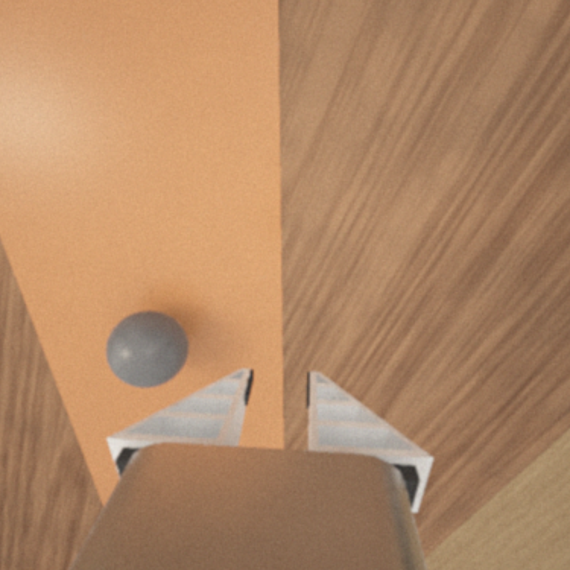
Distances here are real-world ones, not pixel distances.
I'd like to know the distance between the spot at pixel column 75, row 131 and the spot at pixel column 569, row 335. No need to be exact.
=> 38 cm
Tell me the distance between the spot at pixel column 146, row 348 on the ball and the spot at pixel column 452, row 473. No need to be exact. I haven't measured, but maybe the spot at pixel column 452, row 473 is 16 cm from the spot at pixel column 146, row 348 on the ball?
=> 32 cm
